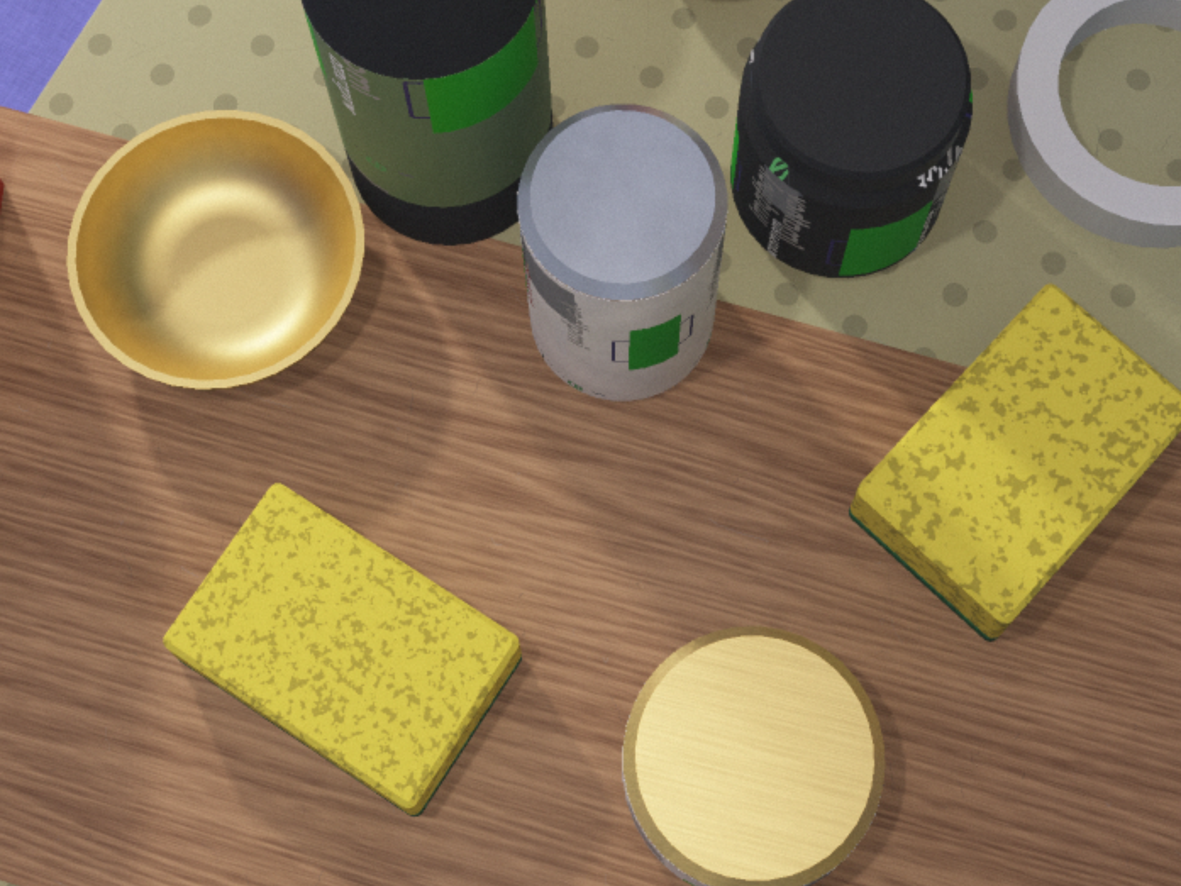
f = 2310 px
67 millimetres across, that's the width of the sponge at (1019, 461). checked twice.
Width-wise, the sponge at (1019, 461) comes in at 67 millimetres.
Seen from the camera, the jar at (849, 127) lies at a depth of 761 millimetres.
